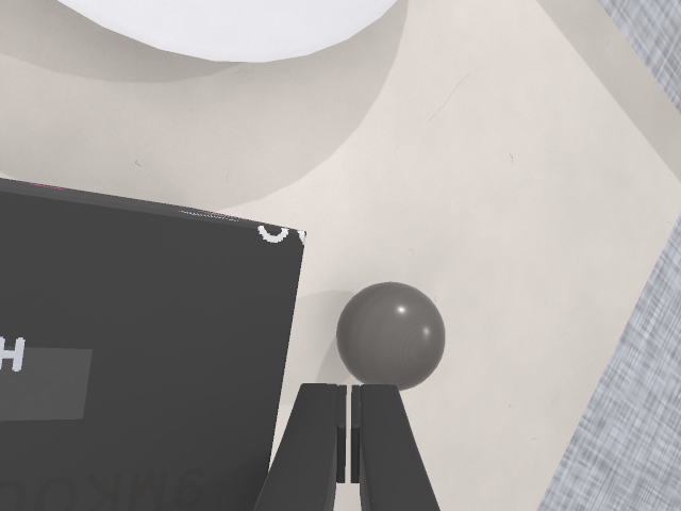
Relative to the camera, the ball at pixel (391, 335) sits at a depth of 18.6 cm.
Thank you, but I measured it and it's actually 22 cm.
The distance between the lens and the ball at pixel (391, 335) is 22 cm.
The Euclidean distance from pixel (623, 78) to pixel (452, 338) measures 17.6 cm.
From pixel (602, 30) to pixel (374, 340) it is 21.8 cm.
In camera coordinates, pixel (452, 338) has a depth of 28.8 cm.
